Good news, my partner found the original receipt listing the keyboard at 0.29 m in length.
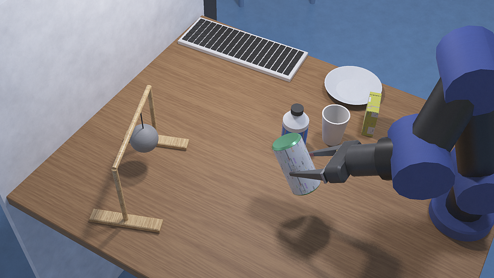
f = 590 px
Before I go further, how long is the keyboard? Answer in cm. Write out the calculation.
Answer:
Actual span ~ 29.0 cm (given)
So the length is 29.0 cm.
